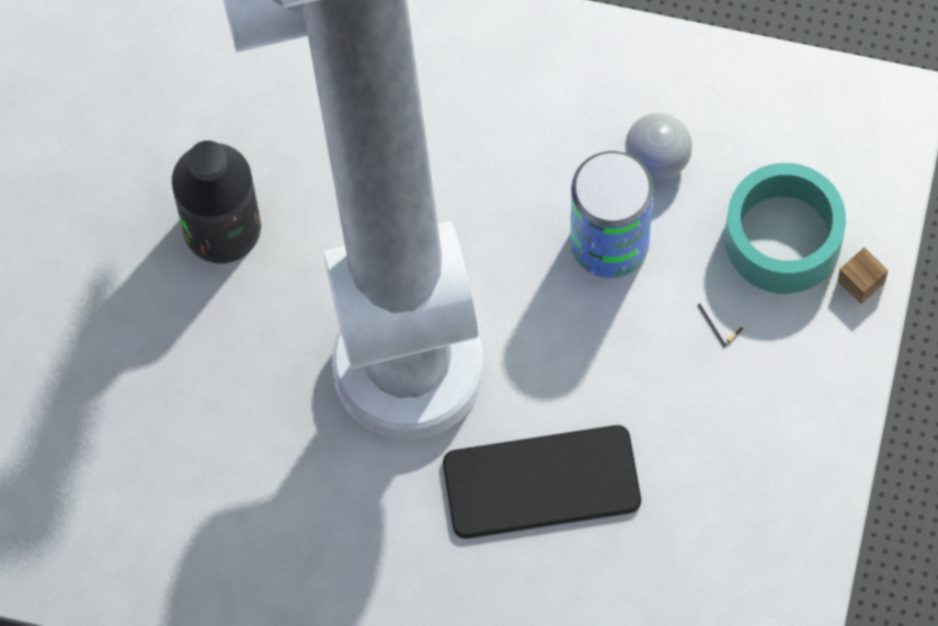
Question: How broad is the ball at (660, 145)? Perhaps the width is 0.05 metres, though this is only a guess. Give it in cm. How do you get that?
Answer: Depth ≈ 296.8 cm
Endpoints: (636, 120), (684, 167)
Size in the image = √((684 - 636)² + (167 - 120)²) = 67 px
Focal length ≈ 3580 px
Real size = depth · size in the image / focal length = 296.8 · 67 / 3580 = 5.6 cm
